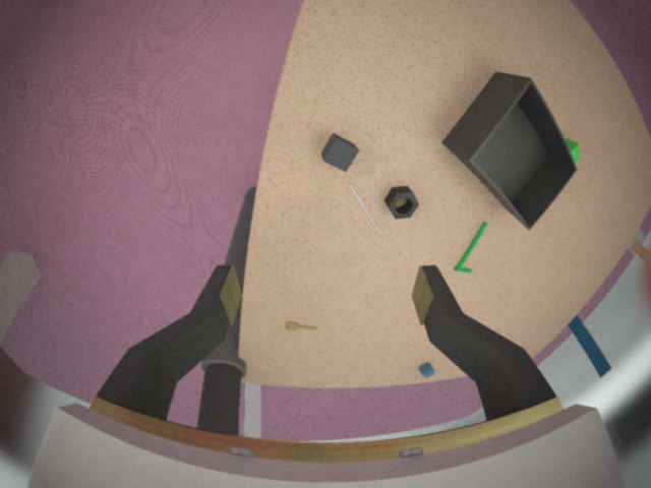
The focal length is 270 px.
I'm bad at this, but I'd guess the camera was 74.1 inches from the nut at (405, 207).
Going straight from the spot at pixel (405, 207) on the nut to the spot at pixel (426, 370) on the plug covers 17.4 inches.
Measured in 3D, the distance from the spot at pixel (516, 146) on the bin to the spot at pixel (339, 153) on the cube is 9 inches.
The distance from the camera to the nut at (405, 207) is 11.6 inches.
